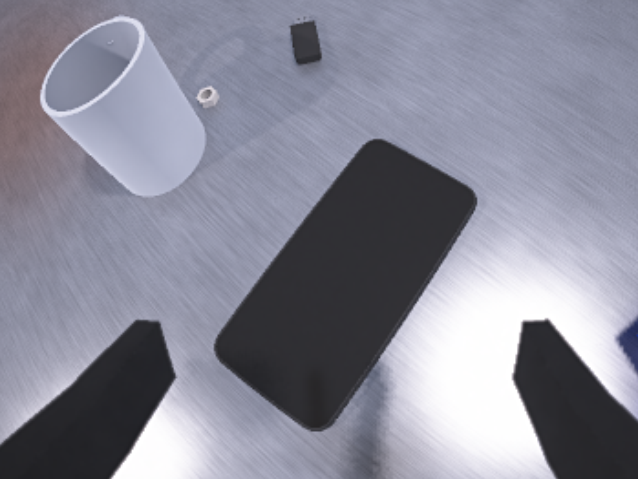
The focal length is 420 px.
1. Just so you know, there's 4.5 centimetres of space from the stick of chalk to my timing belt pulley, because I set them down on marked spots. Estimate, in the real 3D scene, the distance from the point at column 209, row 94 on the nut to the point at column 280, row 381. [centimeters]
19.4
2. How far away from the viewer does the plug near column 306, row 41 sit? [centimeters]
26.9
